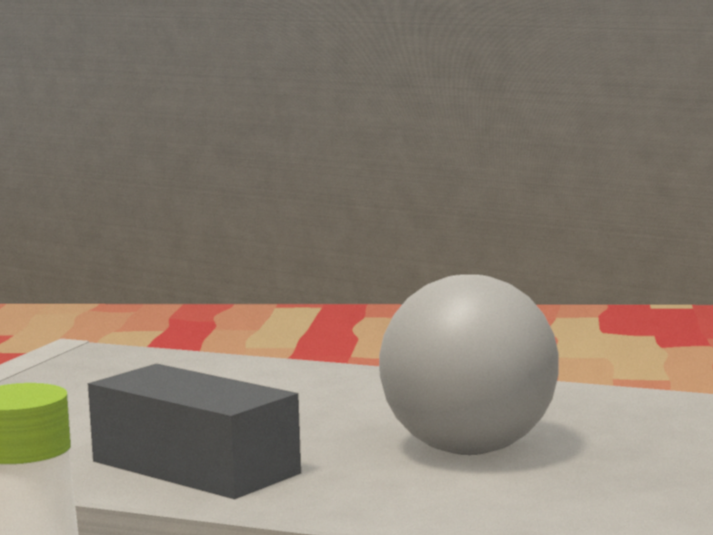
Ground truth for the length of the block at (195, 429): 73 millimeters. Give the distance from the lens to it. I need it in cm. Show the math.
True size ≈ 7.3 cm, as given
Opposite edges: (89, 409), (300, 453)
Size in pixels = √((300 − 89)² + (453 − 409)²) = 216 px
Focal length ≈ 1700 px
Distance = focal length × true size / size in pixels = 1700 × 7.3 / 216 = 57.5 cm
